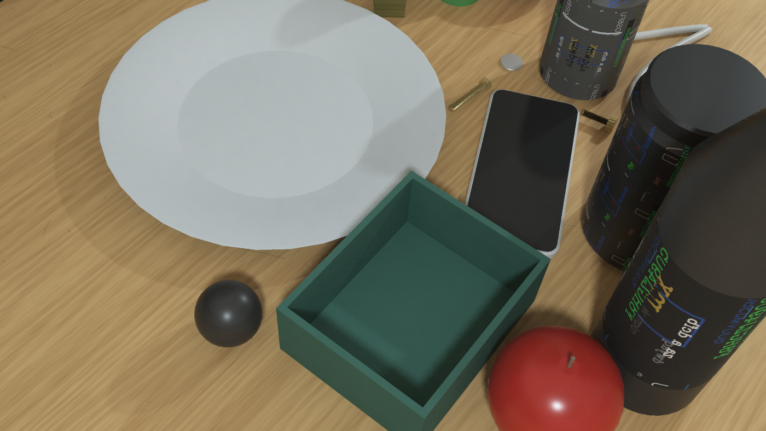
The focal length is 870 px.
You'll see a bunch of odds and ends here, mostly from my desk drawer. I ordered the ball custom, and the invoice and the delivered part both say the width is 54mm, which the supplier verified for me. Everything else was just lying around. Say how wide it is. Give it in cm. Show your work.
Physical span = 5.4 cm (from the question)
Answer: 5.4 cm
